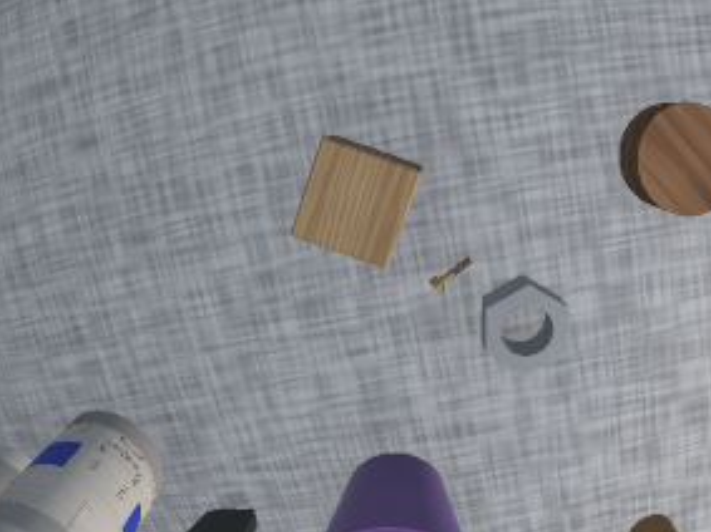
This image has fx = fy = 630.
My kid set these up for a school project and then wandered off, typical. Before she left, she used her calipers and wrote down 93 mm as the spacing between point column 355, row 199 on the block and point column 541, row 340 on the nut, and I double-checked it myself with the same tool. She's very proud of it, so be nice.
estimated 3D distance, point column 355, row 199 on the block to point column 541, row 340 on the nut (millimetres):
93
